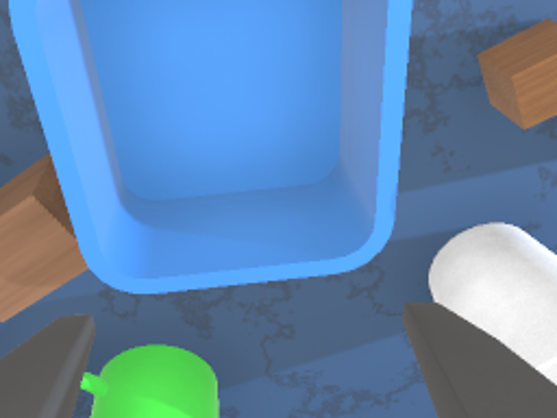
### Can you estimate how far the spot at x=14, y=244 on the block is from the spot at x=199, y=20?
12.6 cm

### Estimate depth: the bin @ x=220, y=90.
26.3 cm

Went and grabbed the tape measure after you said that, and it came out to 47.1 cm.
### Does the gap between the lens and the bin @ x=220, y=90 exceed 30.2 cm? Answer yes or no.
yes

